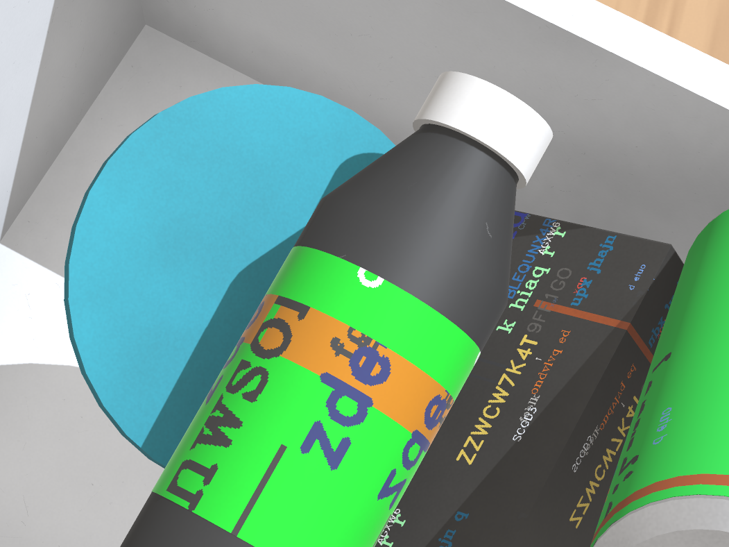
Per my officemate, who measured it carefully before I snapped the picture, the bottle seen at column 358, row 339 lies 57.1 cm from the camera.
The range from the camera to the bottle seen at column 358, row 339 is 57.1 cm.
